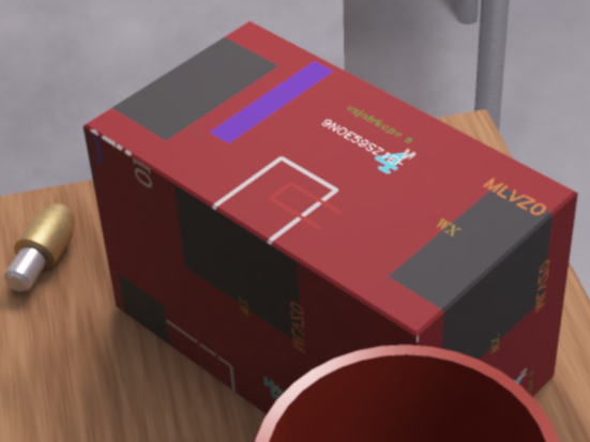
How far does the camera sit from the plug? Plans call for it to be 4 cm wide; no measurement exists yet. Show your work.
Actual size ≈ 1.4 cm
Endpoints: (21, 236), (57, 259)
Size in the image = √((57 − 21)² + (259 − 236)²) = 43 px
Focal length ≈ 1380 px
Depth = focal length × actual size / size in the image = 1380 × 1.4 / 43 = 44.9 cm
